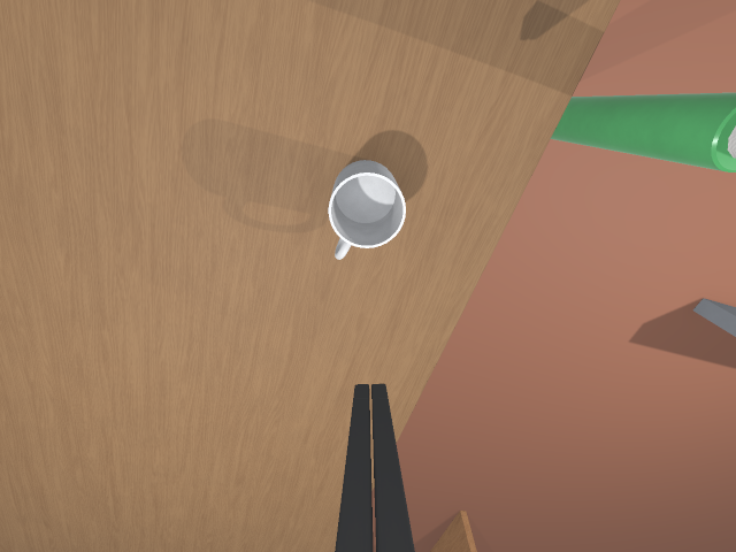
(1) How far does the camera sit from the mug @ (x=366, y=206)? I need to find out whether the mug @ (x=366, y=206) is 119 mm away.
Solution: 442 mm
